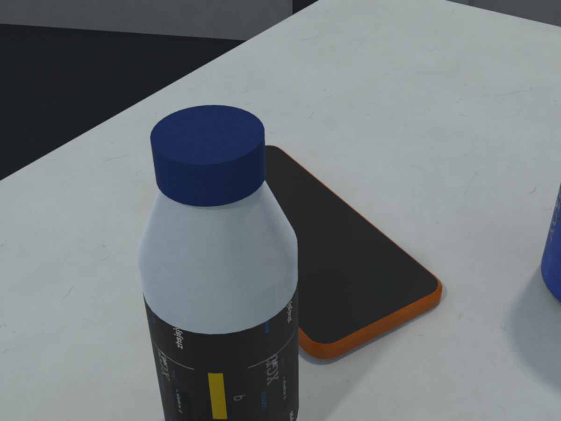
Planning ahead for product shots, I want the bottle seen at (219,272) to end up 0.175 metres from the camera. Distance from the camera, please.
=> 0.202 metres
